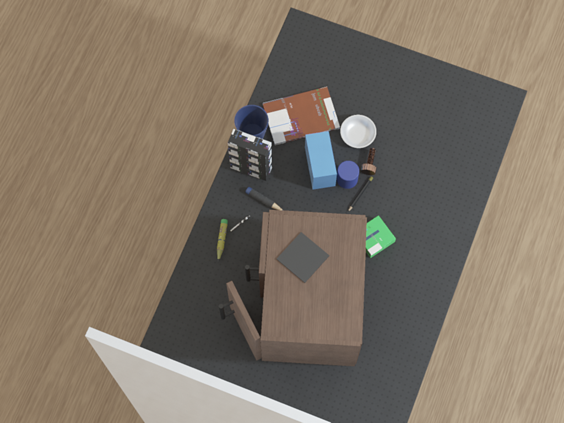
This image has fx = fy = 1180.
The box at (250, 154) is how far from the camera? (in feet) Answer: 9.5 ft
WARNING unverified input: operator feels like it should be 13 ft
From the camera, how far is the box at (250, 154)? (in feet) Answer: 9.5 ft
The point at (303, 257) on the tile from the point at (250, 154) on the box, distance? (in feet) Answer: 1.1 ft
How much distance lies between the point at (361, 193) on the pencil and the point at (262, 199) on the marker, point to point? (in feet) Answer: 0.8 ft
